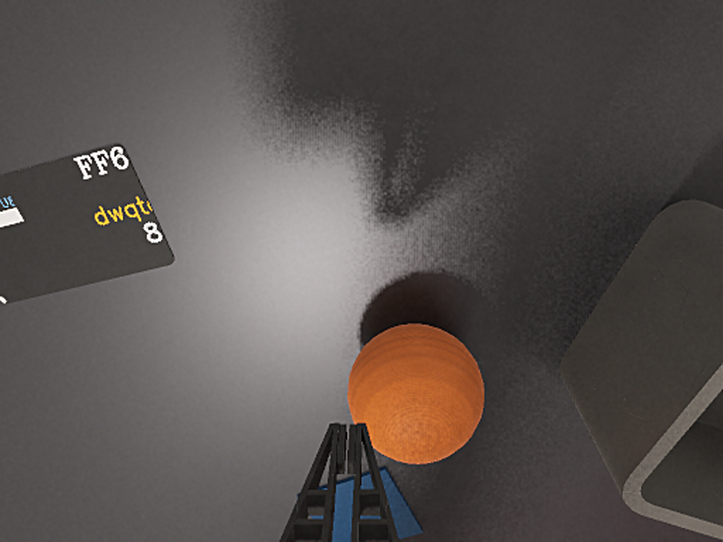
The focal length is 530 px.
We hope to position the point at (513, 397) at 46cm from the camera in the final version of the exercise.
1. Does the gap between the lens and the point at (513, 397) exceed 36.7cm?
No
